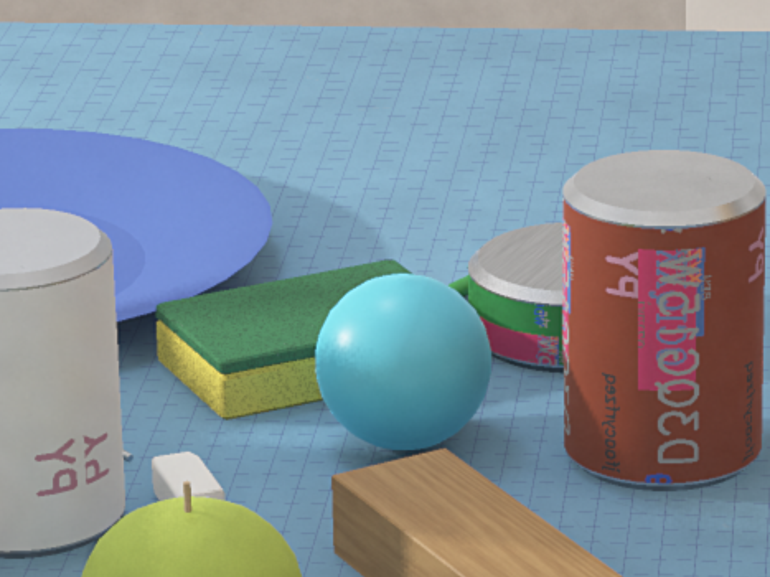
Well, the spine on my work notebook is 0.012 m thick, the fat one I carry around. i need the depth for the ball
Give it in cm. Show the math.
Real size ≈ 6.5 cm
Edges: (315, 361), (490, 361)
Size in the image = 490 - 315 = 175 px
Focal length ≈ 3820 px
Depth = focal length · real size / size in the image = 3820 · 6.5 / 175 = 141.9 cm
